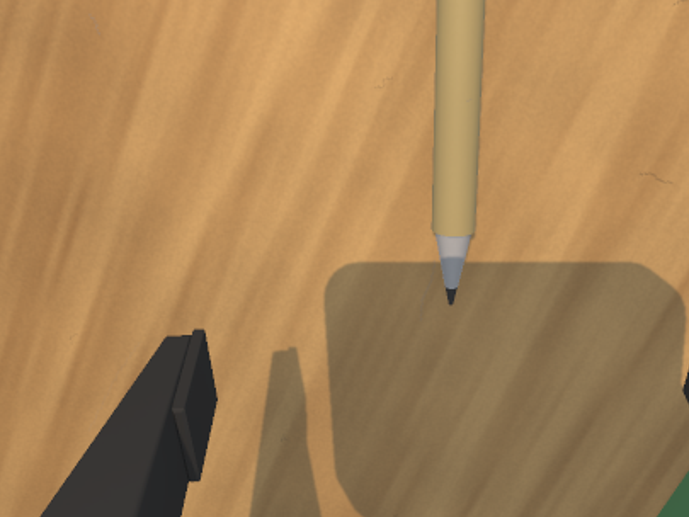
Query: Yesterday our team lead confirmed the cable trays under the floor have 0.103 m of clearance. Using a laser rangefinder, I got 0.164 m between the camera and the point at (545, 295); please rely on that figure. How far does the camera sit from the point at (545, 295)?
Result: It's 0.164 m away.
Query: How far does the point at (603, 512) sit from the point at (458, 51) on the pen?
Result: I get 0.113 m.
